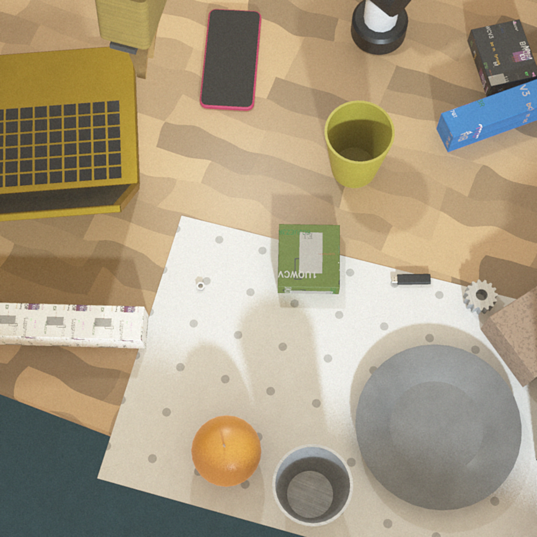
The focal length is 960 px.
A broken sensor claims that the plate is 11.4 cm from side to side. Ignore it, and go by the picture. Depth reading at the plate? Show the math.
Real size ≈ 19.1 cm
Edges: (378, 367), (498, 487)
Apparent size = √((498 - 378)² + (487 - 367)²) = 170 px
Distance = focal length · real size / apparent size = 960 · 19.1 / 170 = 107.9 cm
